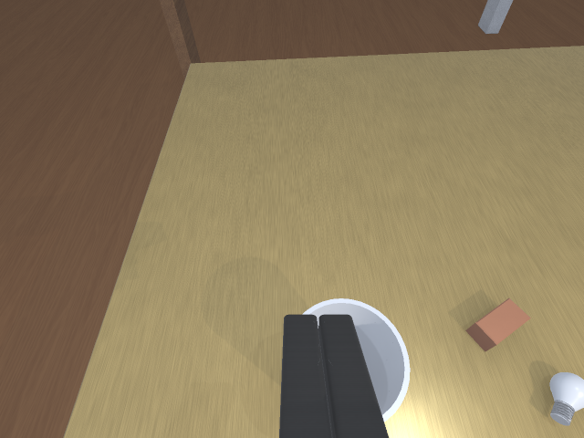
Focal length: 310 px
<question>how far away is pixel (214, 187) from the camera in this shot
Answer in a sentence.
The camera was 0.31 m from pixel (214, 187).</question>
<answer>I'll go with the given 0.31 m.</answer>
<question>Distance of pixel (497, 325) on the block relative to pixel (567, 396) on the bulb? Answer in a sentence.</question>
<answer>I get 0.047 m.</answer>
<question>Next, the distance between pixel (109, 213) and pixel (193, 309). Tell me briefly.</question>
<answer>0.945 m</answer>
